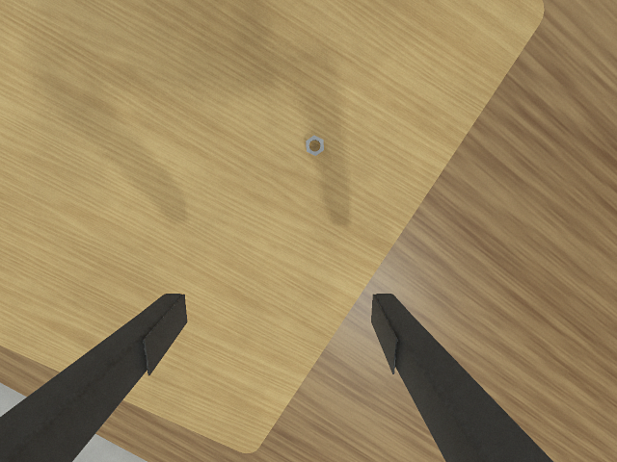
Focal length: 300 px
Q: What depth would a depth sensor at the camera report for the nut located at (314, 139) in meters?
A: 0.163
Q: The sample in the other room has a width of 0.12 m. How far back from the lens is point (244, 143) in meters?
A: 0.169
